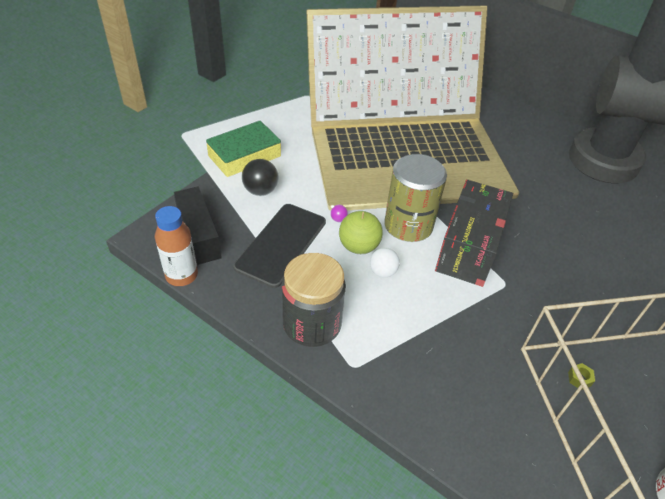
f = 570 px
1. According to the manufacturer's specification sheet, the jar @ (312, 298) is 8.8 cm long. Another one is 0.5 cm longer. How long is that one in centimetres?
9.3
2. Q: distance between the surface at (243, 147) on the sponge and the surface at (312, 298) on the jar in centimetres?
28.5
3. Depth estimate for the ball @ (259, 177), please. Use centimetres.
64.3
